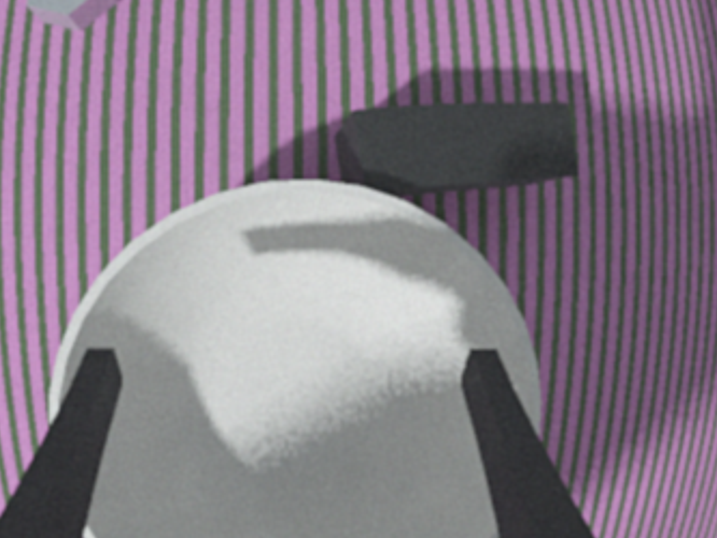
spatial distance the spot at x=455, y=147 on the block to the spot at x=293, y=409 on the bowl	0.108 m
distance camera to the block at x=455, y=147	0.16 m
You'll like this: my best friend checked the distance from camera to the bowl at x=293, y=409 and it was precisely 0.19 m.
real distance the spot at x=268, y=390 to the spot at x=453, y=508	0.081 m
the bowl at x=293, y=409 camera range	0.19 m
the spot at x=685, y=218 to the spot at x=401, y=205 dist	0.167 m
